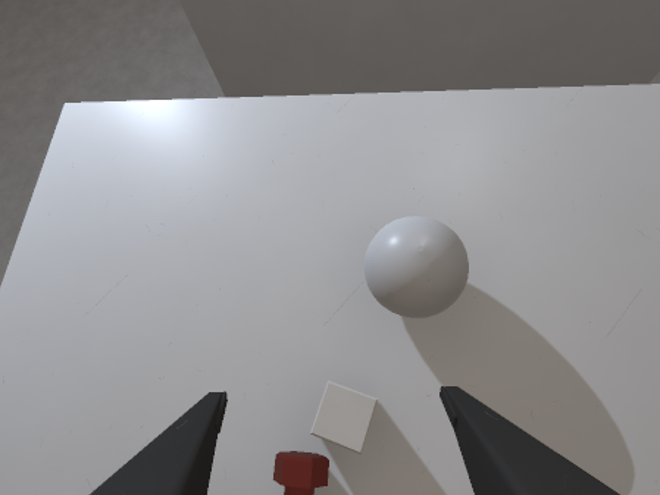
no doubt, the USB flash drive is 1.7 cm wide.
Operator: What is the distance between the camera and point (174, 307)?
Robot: Around 26.1 cm.
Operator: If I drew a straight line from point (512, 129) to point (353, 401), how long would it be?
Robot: I'd say 21.3 cm.
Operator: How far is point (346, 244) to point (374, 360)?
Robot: Roughly 7.6 cm in a straight line.
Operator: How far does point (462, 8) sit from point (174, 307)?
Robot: Just about 53.5 cm.
